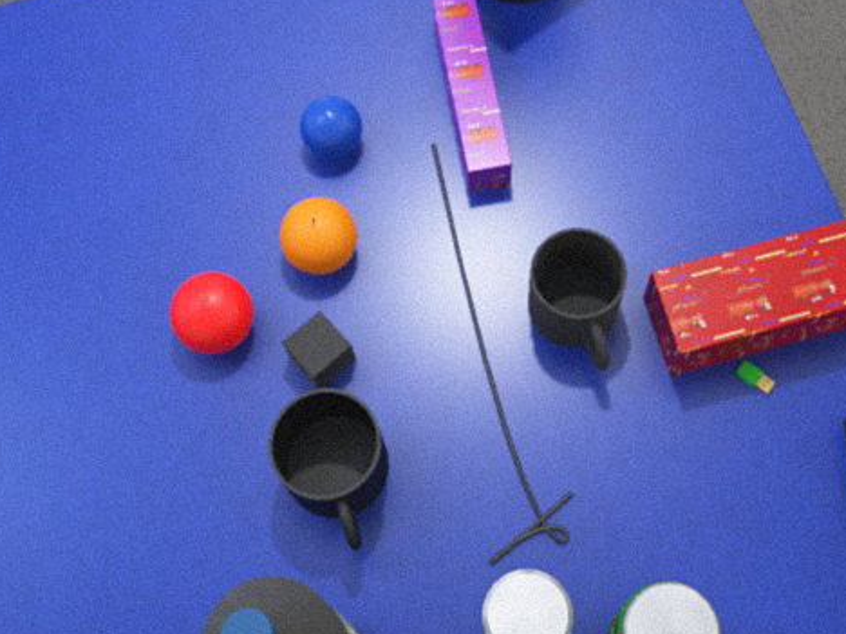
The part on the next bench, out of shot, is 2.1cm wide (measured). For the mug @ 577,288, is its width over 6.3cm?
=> yes
